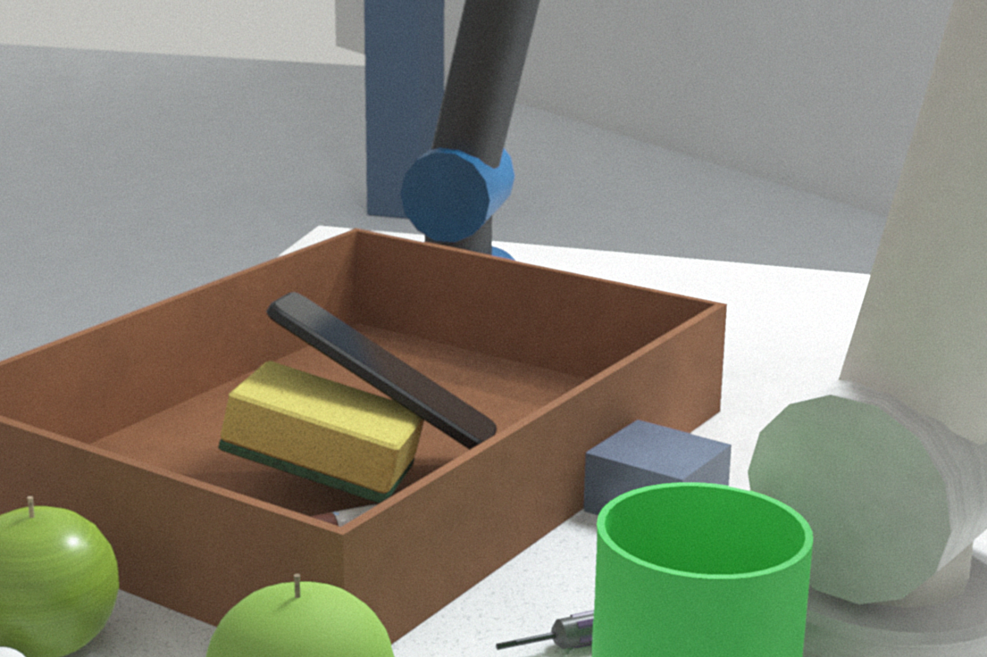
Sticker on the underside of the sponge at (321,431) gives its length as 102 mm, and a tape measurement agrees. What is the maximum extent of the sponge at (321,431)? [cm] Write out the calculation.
Actual span = 10.2 cm (your figure)
No estimate is needed, so the answer is 10.2 cm.
